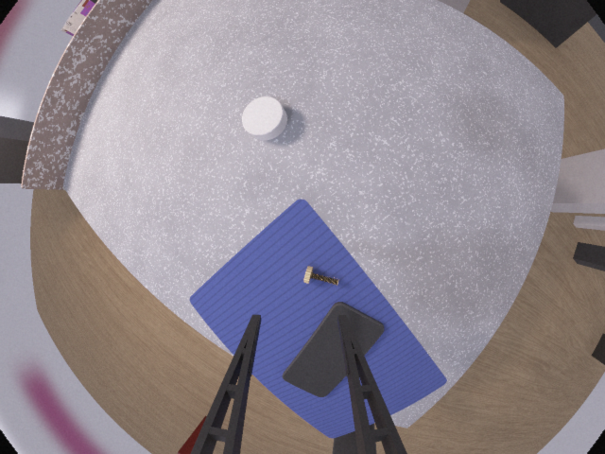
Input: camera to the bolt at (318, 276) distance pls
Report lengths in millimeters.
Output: approx. 242 mm
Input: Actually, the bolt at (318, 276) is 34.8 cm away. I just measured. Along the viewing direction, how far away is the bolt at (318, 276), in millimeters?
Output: 348 mm
